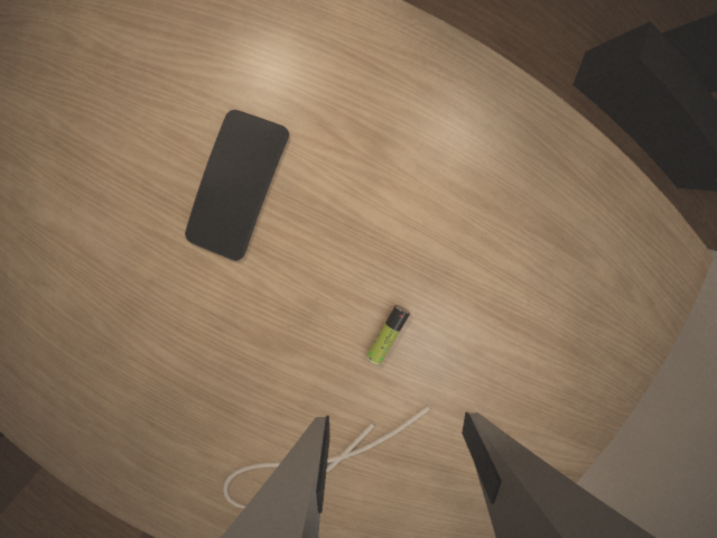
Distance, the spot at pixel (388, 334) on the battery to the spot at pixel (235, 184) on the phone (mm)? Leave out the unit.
214

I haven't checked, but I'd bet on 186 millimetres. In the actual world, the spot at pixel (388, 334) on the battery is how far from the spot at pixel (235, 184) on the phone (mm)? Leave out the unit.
214

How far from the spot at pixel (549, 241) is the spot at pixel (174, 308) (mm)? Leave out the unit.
428

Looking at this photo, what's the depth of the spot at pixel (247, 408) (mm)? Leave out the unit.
395

